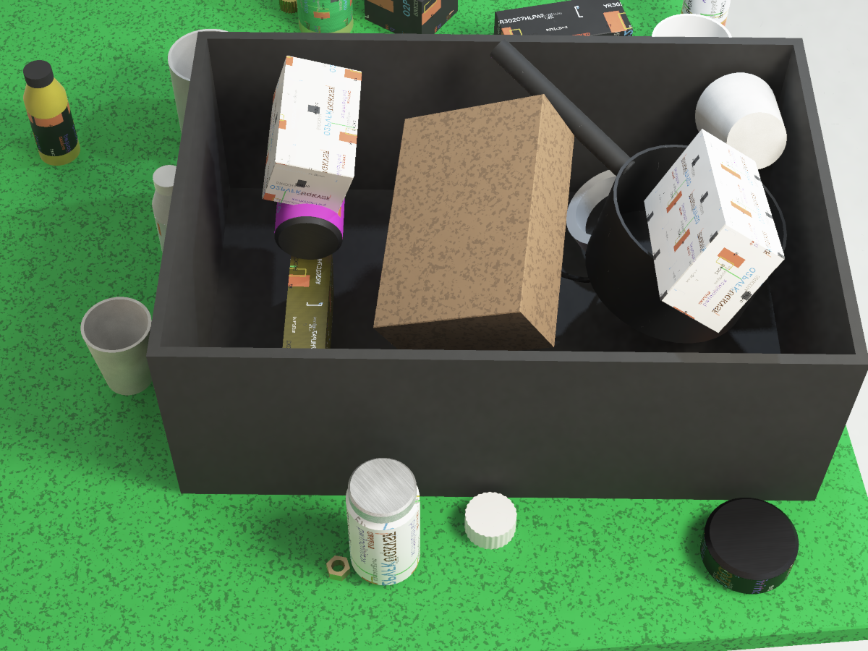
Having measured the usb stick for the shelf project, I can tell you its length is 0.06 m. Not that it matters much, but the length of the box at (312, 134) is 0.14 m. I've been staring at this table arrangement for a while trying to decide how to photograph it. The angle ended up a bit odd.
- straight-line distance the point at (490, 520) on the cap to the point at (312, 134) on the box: 0.4 m
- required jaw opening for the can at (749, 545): 0.09 m
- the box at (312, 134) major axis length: 0.14 m
